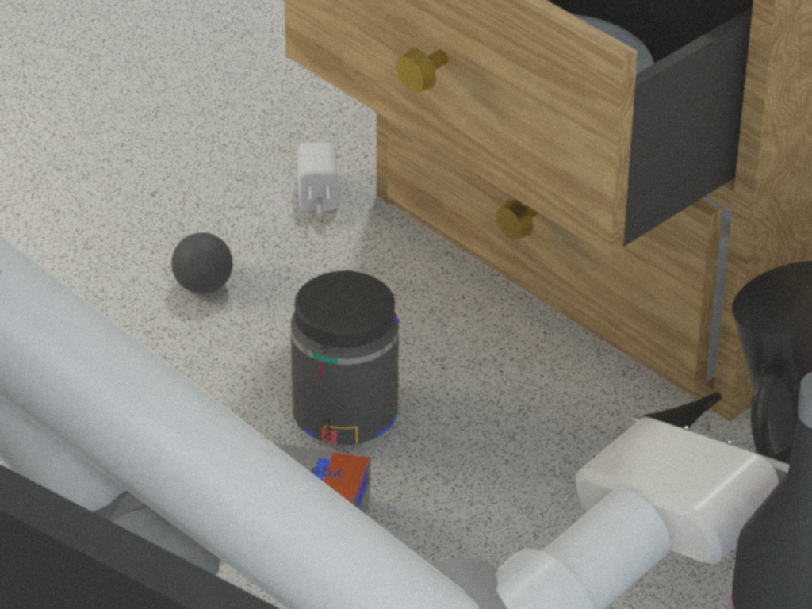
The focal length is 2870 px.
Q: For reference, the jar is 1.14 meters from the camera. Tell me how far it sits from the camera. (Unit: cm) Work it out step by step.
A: Depth = 114.0 cm (your figure)
Answer: 114.0 cm
